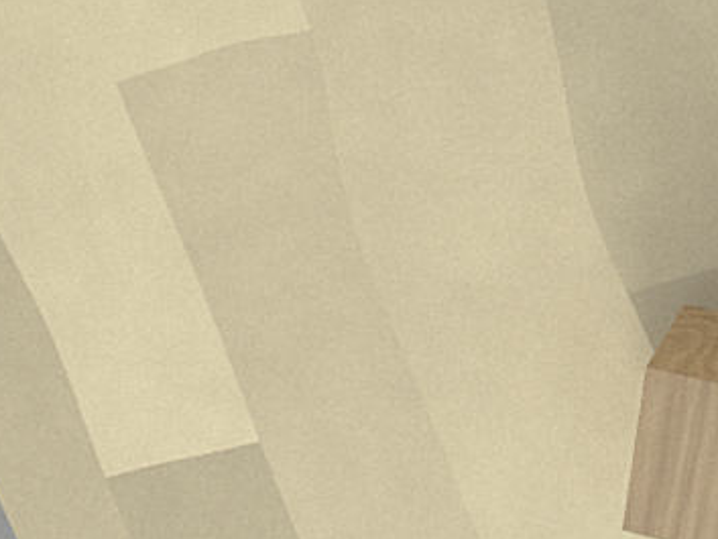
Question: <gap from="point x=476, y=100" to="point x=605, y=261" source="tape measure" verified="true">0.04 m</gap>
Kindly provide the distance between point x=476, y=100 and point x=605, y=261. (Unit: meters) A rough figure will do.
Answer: 0.04 m

